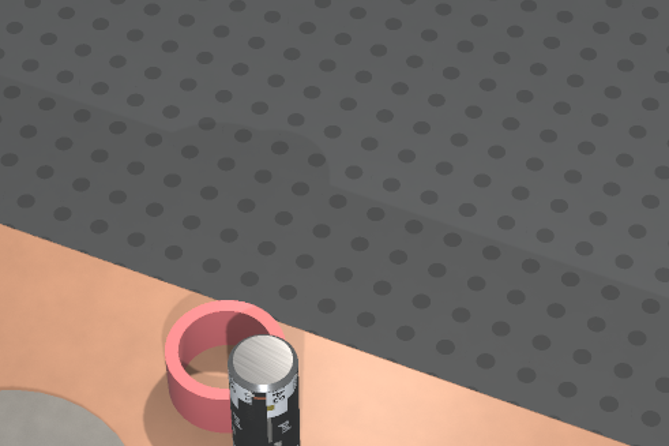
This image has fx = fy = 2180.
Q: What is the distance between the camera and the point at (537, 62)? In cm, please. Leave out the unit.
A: 321
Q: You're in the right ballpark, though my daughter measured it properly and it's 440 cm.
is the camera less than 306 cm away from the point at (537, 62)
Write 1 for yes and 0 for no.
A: 0
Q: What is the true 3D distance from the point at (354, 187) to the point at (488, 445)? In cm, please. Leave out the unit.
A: 184
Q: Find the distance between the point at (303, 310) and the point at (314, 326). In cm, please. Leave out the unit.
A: 4
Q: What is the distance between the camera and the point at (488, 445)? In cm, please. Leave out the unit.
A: 239
